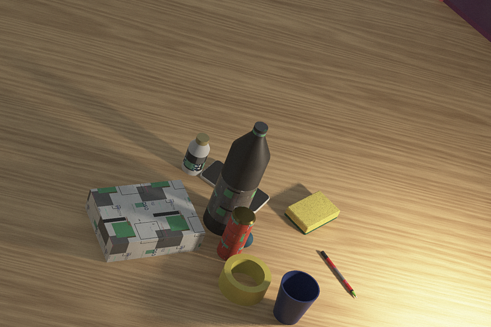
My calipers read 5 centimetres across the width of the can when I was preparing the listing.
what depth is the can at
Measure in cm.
~259 centimeters

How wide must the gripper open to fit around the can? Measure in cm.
5 centimeters

